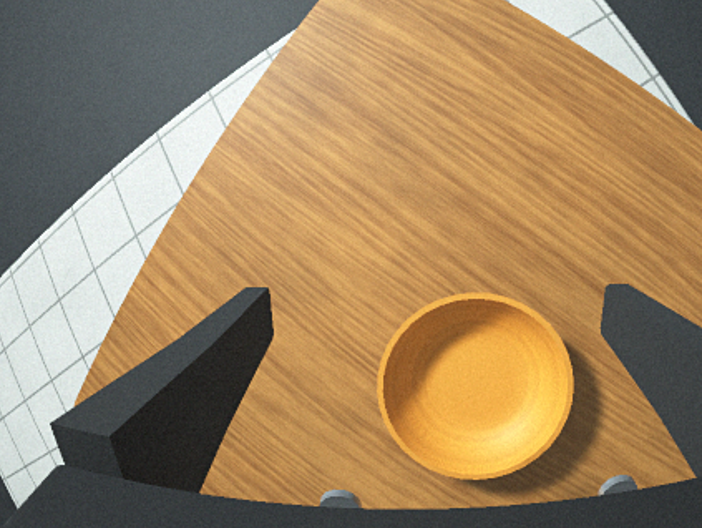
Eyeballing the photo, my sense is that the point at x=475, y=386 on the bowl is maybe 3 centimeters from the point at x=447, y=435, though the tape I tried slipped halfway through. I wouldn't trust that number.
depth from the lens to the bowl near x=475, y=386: 25.7 centimeters.
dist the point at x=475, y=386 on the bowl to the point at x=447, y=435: 3.2 centimeters.
